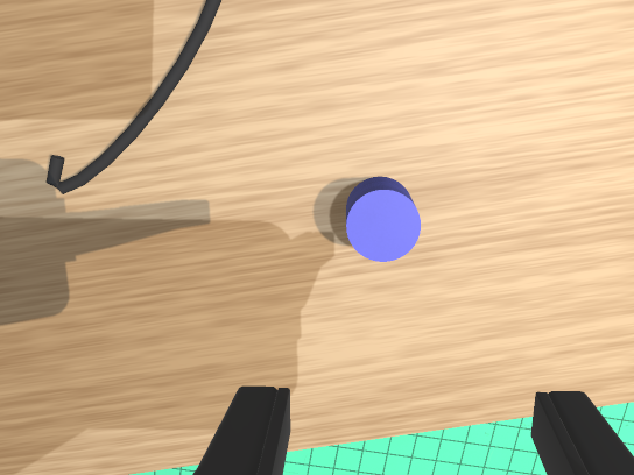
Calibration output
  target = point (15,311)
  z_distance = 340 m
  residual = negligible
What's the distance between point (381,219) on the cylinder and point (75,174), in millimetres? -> 147 mm
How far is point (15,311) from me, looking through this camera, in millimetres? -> Roughly 336 mm. The 340 m figure must have the wrong number or unit.
